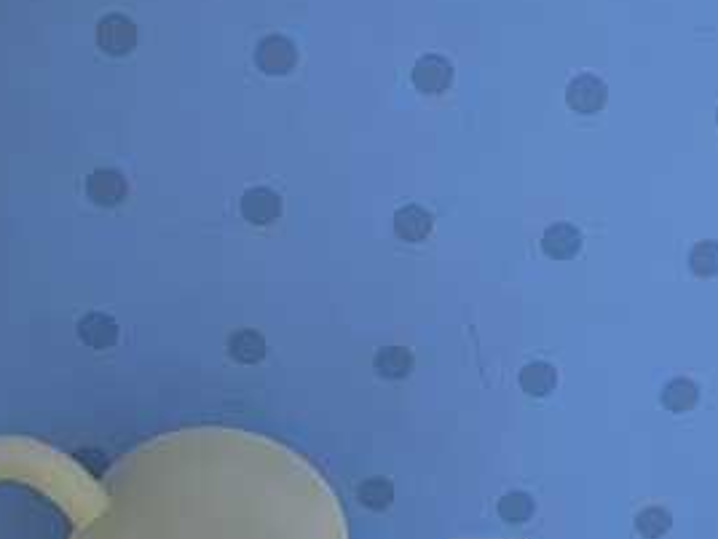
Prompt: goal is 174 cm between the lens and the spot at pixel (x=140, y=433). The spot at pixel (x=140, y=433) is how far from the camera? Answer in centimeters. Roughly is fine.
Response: 31 cm

